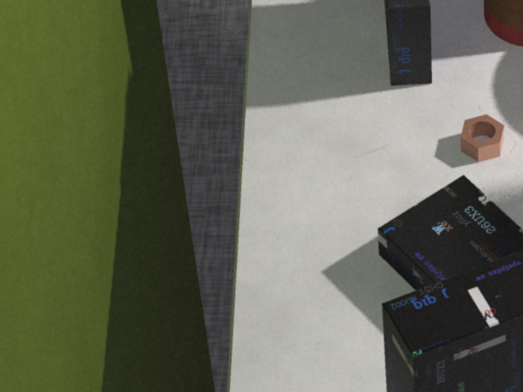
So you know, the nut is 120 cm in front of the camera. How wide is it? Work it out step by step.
Depth = 120.0 cm (given)
Edge pixels: (460, 138), (504, 138)
Size in pixels = 504 - 460 = 44 px
Focal length ≈ 2420 px
Physical size = depth * size in pixels / focal length = 120.0 * 44 / 2420 = 2.2 cm
